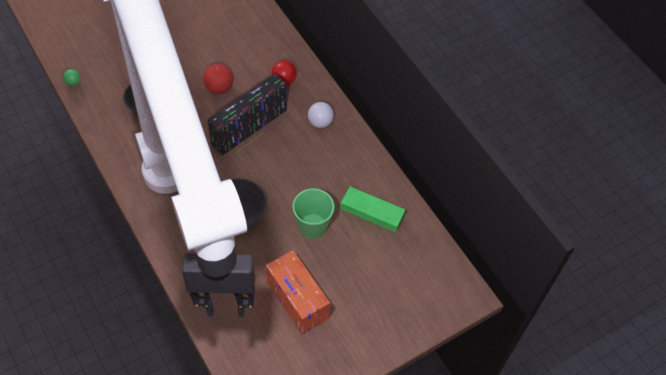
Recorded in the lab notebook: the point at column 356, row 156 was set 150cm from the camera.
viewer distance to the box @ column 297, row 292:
130cm.
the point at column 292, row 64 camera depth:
155cm.
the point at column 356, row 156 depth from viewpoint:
150cm.
